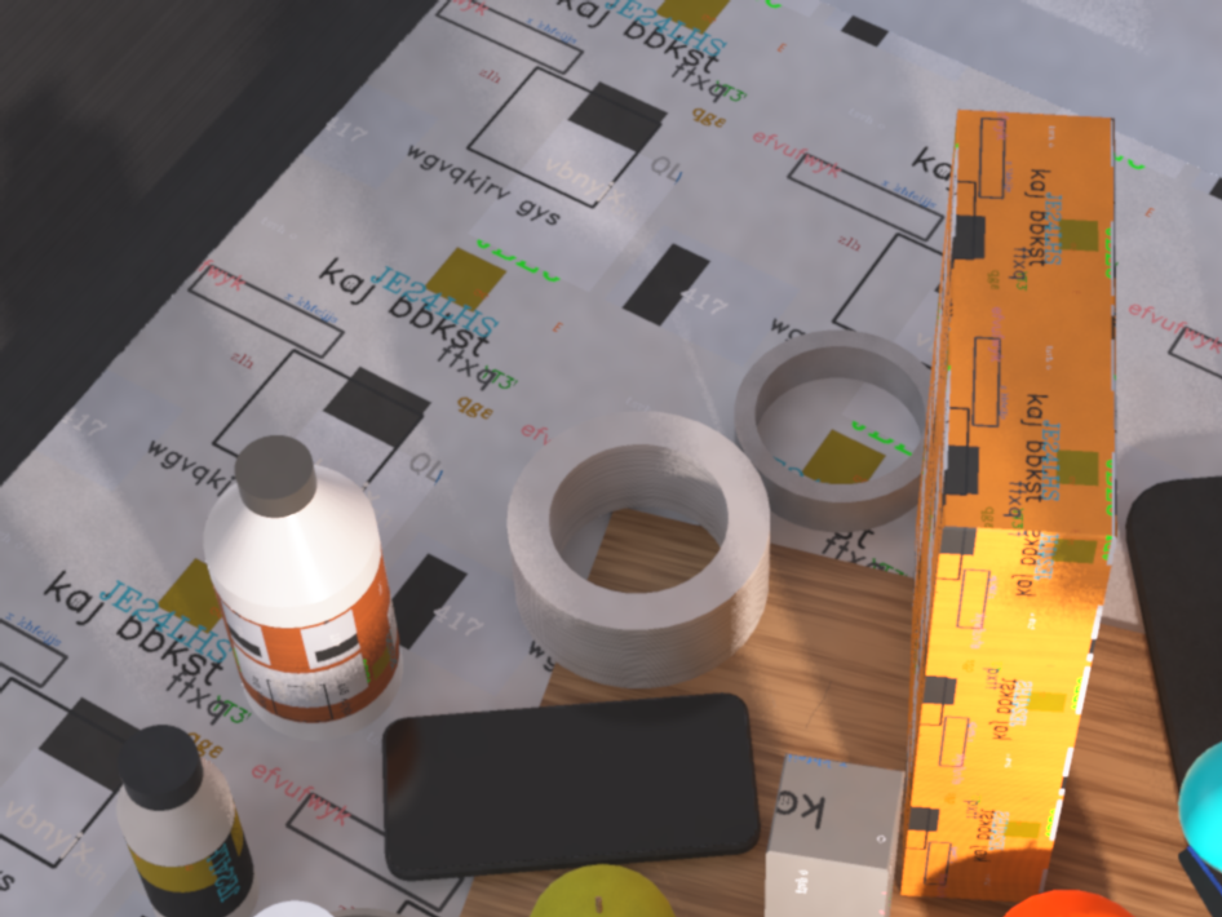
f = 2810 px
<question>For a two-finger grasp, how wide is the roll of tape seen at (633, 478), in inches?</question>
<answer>4.3 inches</answer>
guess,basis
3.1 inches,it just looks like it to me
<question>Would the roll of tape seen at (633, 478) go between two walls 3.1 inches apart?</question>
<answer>no</answer>
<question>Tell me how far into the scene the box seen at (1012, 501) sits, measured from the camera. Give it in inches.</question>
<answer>36.3 inches</answer>
